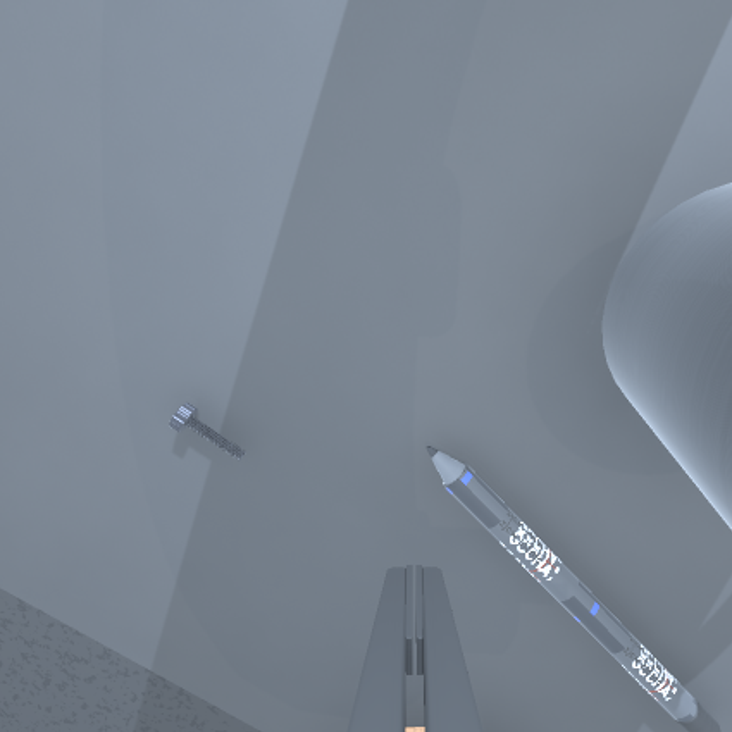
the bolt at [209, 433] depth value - 17.3 cm
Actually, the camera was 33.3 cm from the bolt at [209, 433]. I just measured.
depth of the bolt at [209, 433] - 33.3 cm
